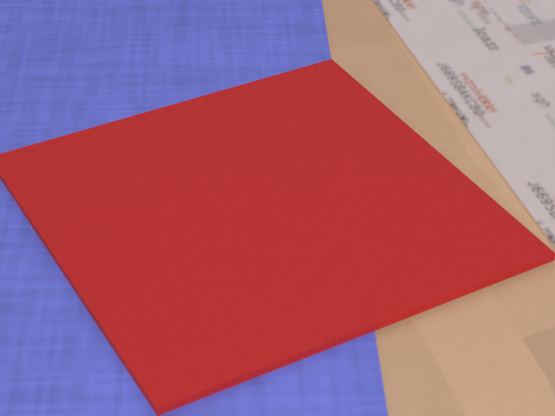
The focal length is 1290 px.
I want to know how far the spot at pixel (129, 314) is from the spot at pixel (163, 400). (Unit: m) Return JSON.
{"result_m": 0.028}
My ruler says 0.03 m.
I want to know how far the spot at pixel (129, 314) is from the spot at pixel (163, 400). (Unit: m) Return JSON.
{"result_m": 0.03}
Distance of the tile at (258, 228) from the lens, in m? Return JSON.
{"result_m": 0.334}
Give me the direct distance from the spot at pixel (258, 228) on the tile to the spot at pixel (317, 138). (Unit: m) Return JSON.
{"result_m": 0.045}
